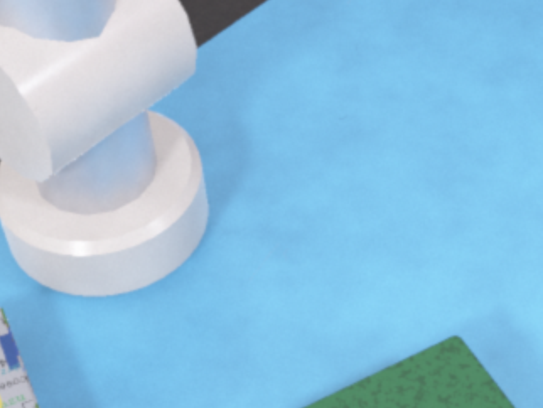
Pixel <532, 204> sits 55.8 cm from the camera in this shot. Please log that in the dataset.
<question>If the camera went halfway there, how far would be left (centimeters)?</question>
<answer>27.9</answer>
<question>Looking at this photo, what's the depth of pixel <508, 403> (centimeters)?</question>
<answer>45.3</answer>
